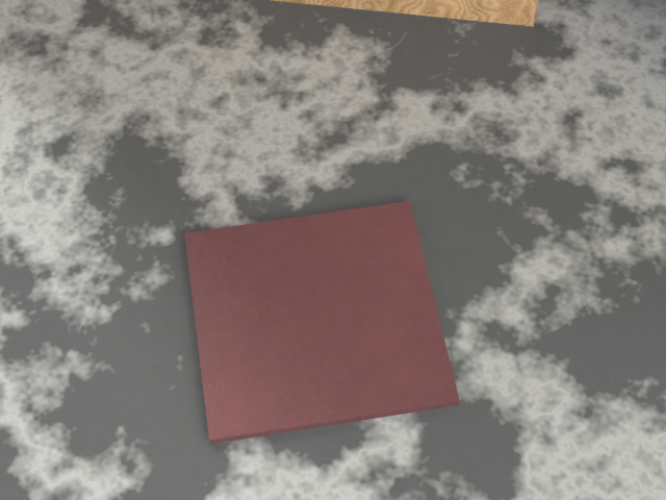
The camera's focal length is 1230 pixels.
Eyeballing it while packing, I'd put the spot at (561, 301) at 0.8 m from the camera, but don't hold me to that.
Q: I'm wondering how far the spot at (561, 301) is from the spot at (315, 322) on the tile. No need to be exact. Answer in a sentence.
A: I'd say 0.08 m.
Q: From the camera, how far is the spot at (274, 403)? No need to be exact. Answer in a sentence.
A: Its depth is about 0.36 m.
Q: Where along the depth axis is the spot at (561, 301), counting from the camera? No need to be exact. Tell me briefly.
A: Around 0.39 m.
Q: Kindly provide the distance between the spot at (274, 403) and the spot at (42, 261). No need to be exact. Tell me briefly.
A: roughly 0.09 m
